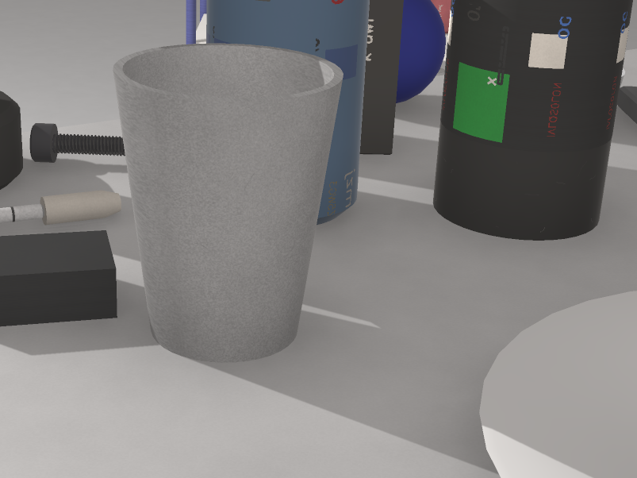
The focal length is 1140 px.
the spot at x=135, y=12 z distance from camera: 453.5 cm
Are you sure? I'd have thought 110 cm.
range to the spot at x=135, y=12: 453.5 cm
